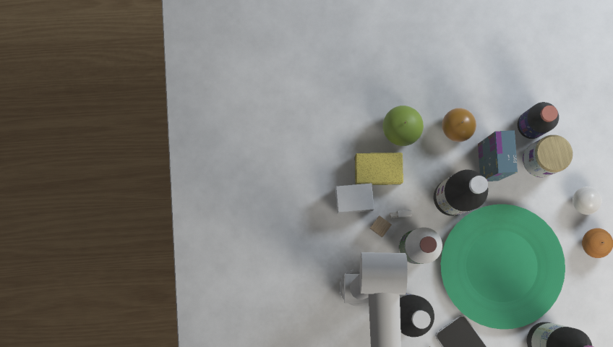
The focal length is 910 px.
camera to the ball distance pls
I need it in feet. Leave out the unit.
6
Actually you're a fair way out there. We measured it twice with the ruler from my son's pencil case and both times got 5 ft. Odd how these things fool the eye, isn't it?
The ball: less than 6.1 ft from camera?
Yep.
